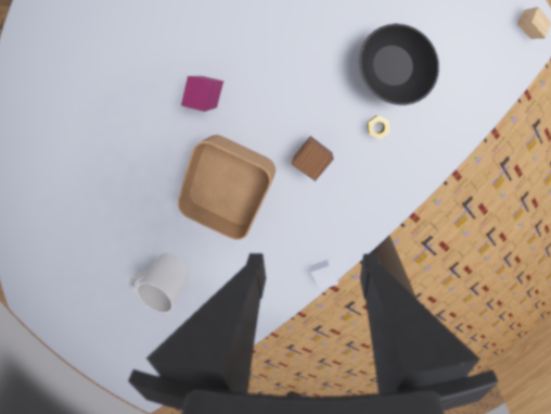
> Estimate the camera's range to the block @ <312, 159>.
About 31 centimeters.
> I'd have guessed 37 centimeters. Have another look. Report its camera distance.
Its depth is about 31 centimeters.
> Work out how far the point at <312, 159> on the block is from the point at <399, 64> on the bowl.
Around 16.3 centimeters.
